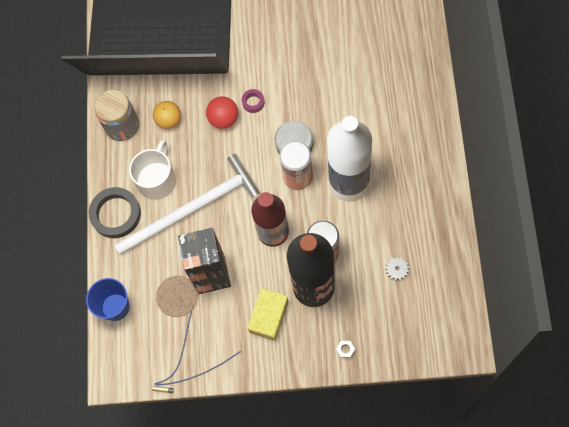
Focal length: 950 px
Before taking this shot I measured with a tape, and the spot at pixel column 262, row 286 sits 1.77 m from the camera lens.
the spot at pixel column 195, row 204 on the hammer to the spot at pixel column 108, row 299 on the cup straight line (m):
0.24
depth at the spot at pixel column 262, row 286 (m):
1.77
